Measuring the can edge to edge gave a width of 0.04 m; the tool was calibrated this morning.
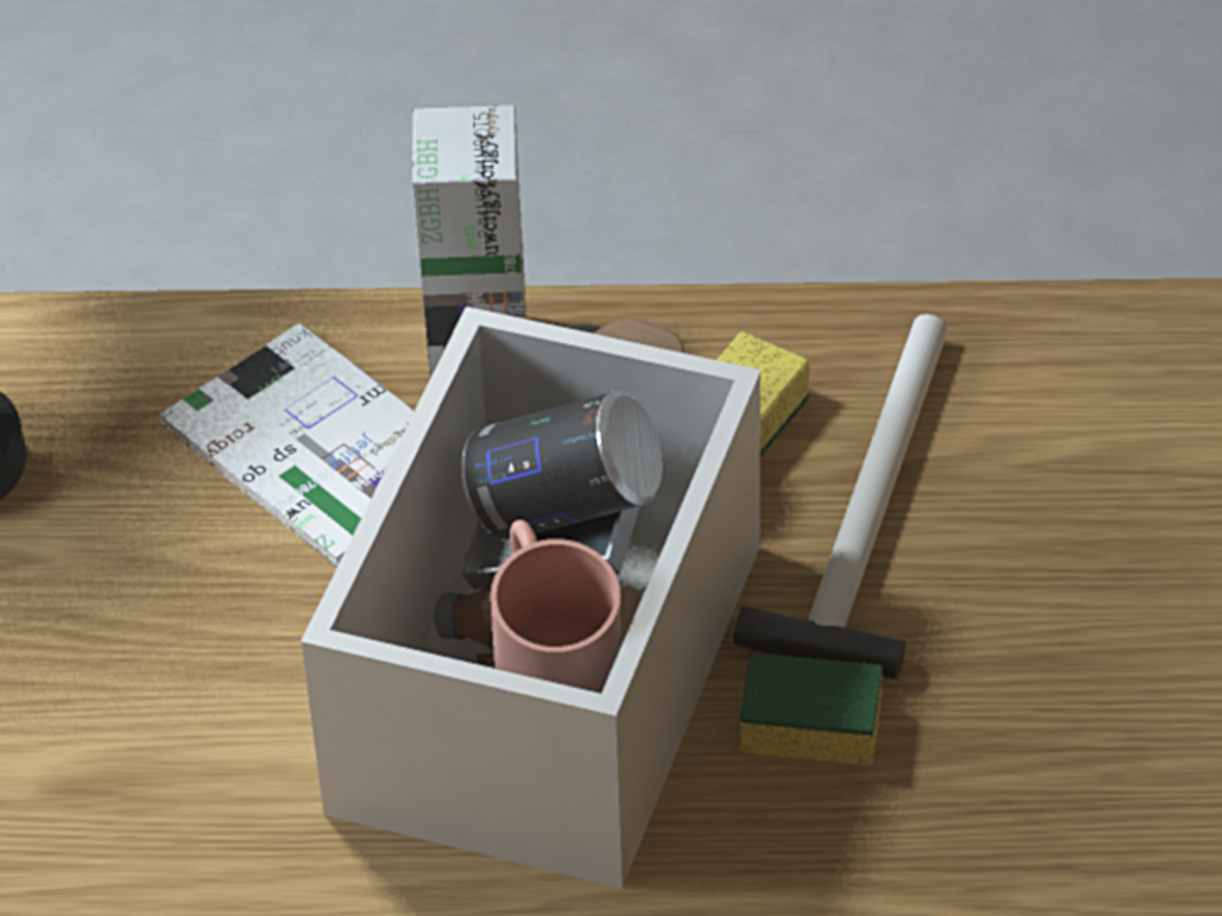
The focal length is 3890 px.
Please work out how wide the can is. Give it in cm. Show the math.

Real span ≈ 4.0 cm (as stated)
Answer: 4.0 cm
